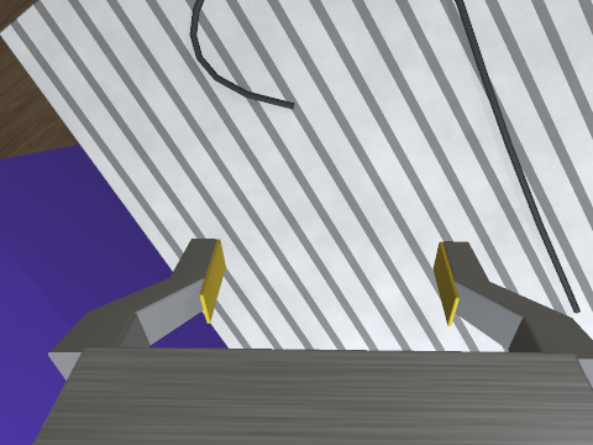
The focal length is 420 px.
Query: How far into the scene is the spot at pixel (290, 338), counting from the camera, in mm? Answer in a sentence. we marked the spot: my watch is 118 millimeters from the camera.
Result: The scene depth at the spot at pixel (290, 338) is 370 millimeters.
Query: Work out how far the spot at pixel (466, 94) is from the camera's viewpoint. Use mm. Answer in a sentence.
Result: The range from the camera to the spot at pixel (466, 94) is 288 millimeters.
